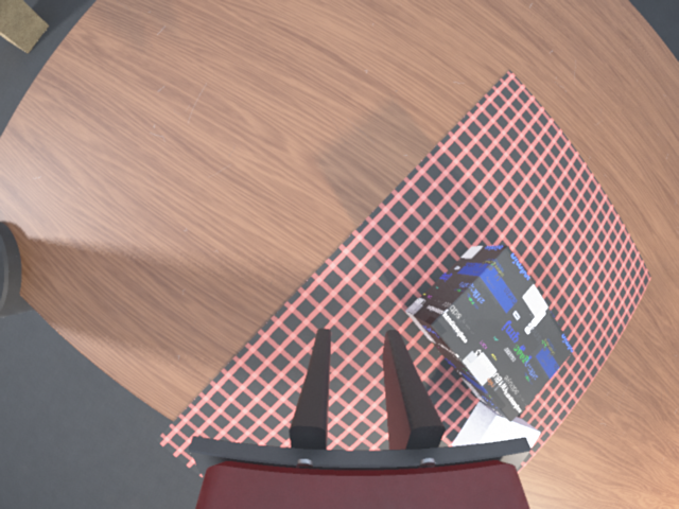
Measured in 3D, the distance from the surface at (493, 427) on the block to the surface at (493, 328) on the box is 9.3cm.
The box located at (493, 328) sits 20.2cm from the camera.
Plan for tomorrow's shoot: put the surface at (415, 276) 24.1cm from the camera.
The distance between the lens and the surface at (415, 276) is 24.9cm.
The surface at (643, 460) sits 29.7cm from the camera.
